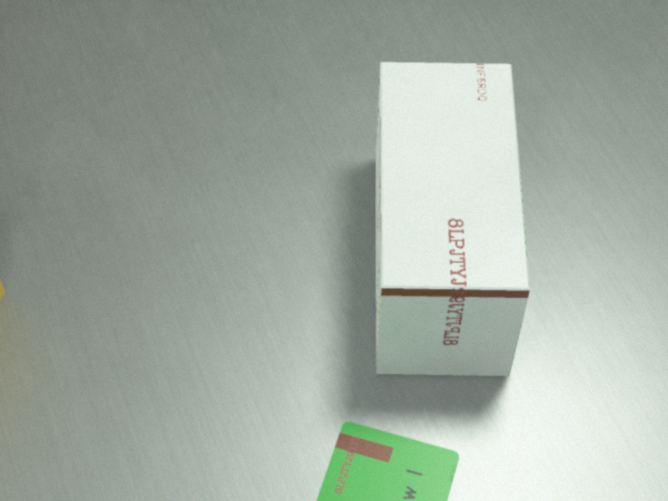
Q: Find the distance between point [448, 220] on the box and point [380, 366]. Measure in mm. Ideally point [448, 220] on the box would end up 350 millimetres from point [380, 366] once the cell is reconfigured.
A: Around 80 millimetres.
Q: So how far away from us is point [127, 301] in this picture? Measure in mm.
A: Around 614 millimetres.
